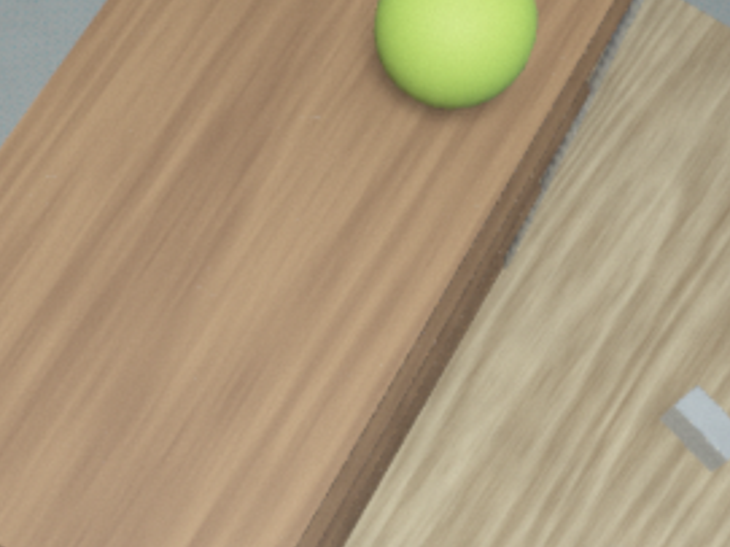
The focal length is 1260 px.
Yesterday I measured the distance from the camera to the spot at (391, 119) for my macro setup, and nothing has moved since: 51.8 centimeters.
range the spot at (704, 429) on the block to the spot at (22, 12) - 139.1 centimeters
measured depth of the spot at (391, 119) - 51.8 centimeters
